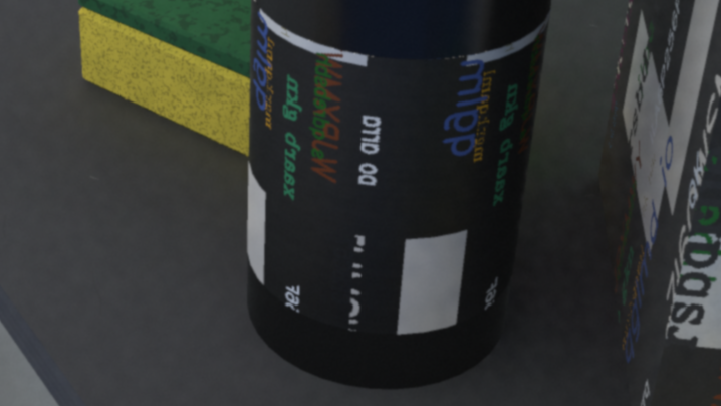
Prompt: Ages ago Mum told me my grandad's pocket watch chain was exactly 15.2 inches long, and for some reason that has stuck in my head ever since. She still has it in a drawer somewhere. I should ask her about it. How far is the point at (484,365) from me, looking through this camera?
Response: 11.9 inches

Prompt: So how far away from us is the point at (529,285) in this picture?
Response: 12.8 inches

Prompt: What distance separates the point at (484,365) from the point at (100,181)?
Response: 4.4 inches

